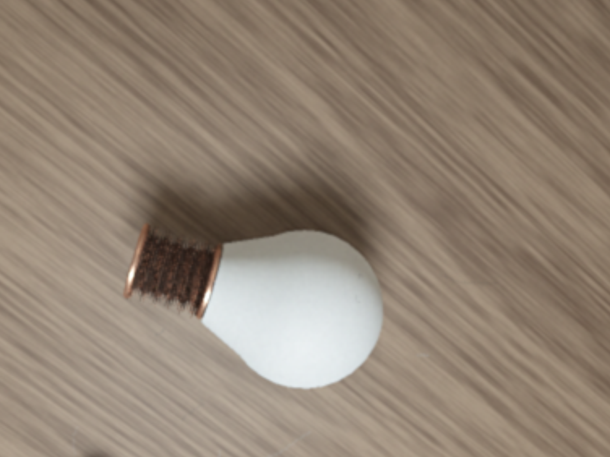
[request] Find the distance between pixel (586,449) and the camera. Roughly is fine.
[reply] roughly 29cm
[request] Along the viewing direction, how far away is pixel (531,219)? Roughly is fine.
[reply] roughly 27cm
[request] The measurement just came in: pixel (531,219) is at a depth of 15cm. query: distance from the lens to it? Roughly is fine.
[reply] 15cm
